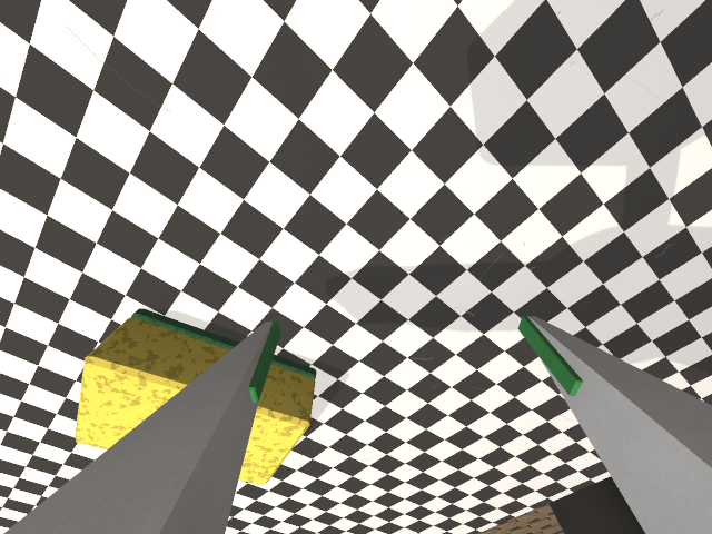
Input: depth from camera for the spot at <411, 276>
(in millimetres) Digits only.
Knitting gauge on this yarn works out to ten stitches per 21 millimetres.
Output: 138
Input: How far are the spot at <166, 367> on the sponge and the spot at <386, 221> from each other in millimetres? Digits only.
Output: 117
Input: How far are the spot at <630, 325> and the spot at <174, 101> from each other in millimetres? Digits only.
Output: 242
